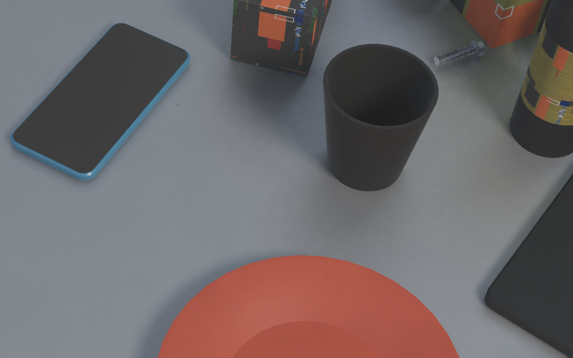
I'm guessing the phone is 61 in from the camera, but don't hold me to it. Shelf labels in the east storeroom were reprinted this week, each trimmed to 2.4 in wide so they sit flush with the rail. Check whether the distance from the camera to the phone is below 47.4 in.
Yes

